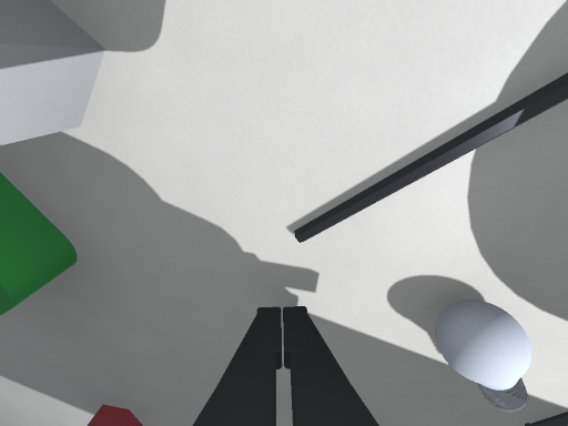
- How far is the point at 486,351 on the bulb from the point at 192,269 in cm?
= 9.7
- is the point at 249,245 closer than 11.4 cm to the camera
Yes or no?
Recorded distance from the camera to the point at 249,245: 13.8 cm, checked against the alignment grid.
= no
